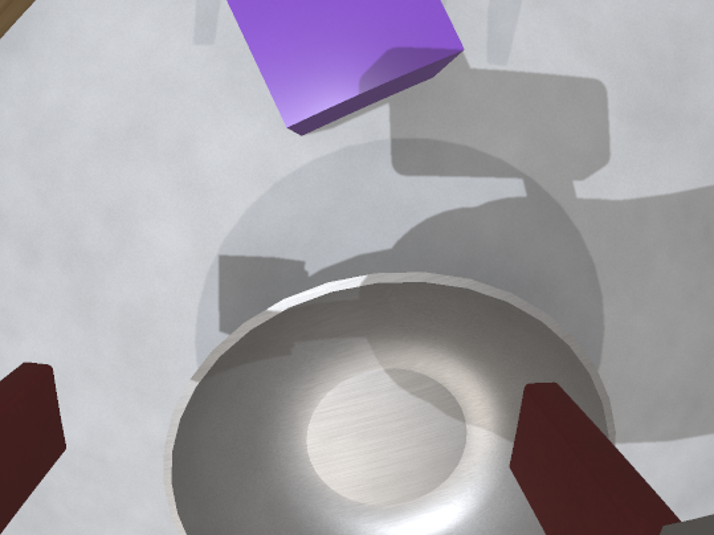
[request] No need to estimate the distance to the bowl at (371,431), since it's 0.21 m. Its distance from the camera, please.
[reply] The z-distance from the camera to the bowl at (371,431) is 0.21 m.
